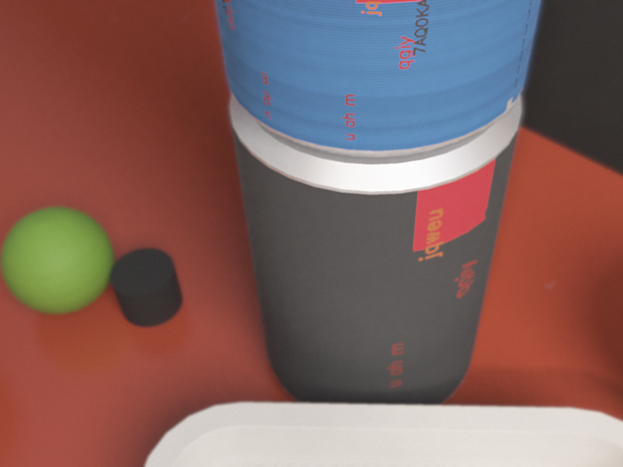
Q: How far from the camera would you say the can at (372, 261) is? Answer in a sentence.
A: The can at (372, 261) sits about 6.8in away.
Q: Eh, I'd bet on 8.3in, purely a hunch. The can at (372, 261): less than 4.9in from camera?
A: no
